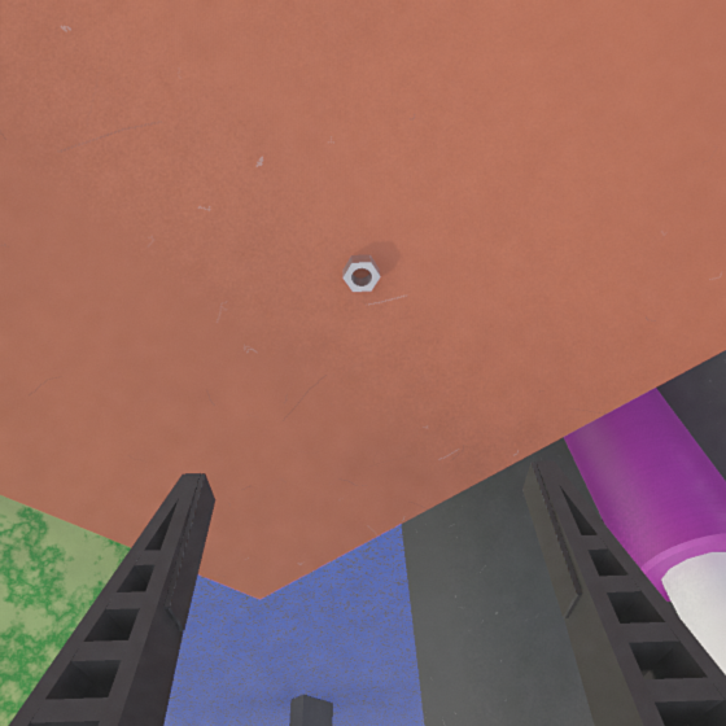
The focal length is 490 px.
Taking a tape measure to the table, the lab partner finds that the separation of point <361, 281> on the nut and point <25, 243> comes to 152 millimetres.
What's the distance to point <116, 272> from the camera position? 232 millimetres.
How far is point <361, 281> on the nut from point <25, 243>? 152 millimetres.
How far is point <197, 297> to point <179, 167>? 63 millimetres.
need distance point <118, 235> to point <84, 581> 480 millimetres.
